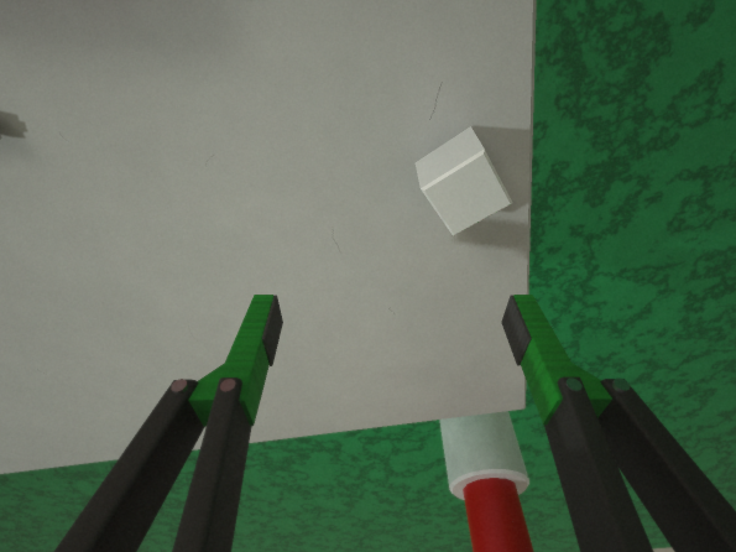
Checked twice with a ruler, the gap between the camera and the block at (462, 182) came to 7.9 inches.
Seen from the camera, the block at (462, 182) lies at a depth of 7.9 inches.
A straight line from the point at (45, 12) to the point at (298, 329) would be 10 inches long.
